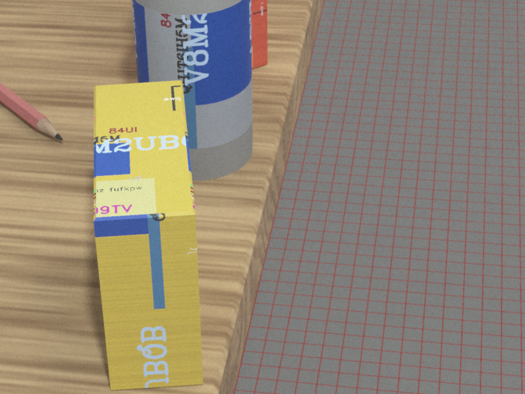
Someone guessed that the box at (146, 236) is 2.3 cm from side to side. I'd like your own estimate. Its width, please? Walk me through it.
Depth ≈ 40.6 cm
Edge pixels: (96, 238), (196, 232)
Apparent span = √((196 - 96)² + (238 - 232)²) = 100 px
Focal length ≈ 1360 px
Real span = depth · apparent span / focal length = 40.6 · 100 / 1360 = 3.0 cm
